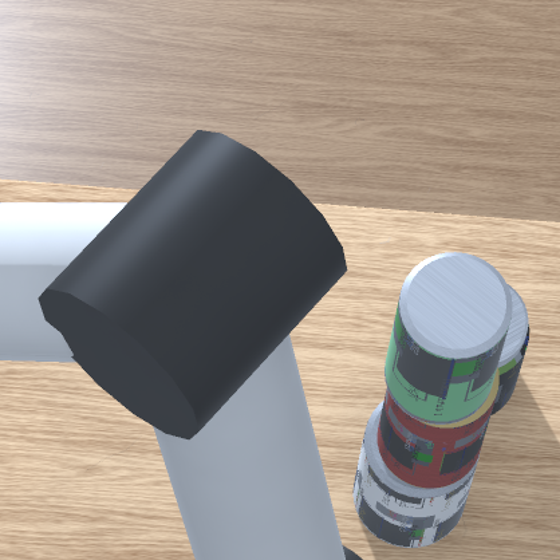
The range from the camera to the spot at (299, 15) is 367 centimeters.
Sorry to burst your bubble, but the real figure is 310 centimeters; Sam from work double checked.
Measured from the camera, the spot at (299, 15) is 310 centimeters away.
